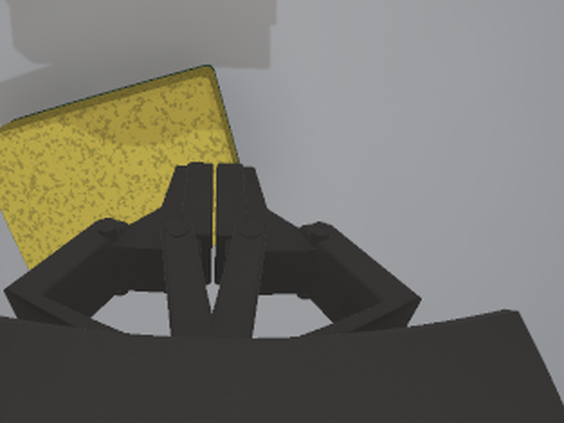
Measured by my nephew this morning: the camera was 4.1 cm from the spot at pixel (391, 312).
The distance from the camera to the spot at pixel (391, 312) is 4.1 cm.
